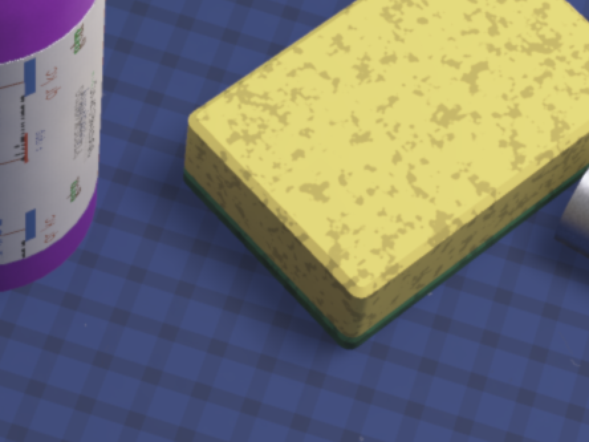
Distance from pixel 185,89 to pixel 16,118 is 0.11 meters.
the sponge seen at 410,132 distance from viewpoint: 0.659 meters
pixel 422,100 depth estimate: 0.664 meters
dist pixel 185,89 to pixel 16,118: 0.11 meters
